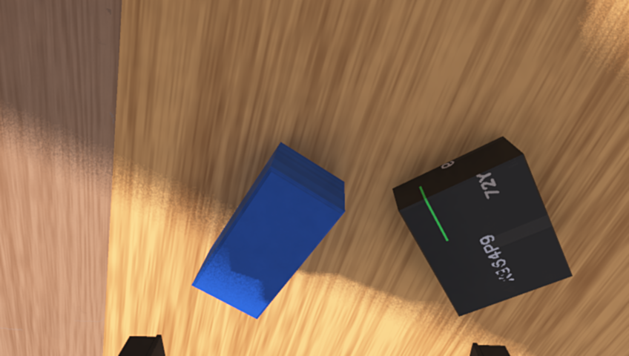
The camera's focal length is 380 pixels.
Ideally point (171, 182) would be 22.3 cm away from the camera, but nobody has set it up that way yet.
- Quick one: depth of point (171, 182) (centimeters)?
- About 17.8 cm
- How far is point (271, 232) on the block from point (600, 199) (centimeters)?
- About 14.5 cm
